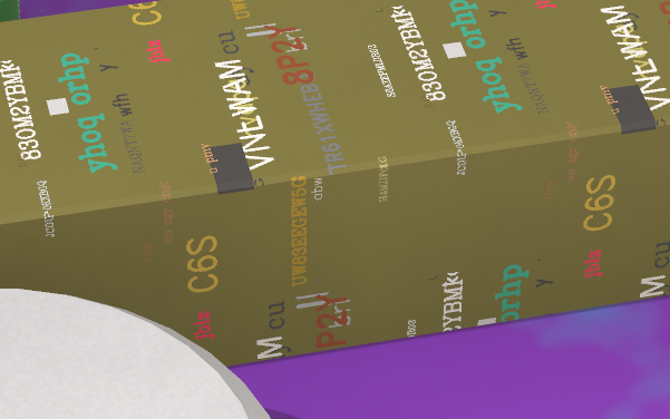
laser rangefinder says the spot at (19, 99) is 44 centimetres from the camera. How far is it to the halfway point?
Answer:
22 centimetres
